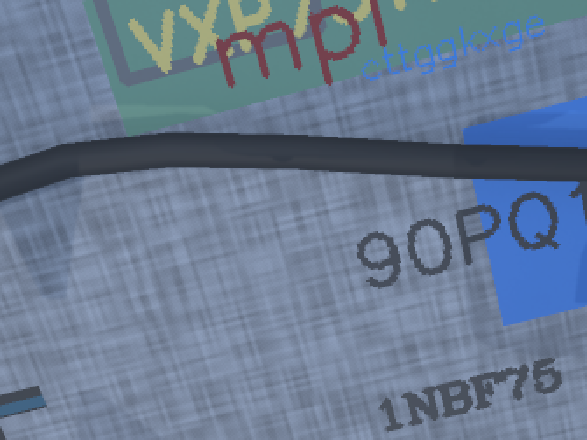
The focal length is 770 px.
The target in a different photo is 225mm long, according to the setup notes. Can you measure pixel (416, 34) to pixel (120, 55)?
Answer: Approximately 56mm.
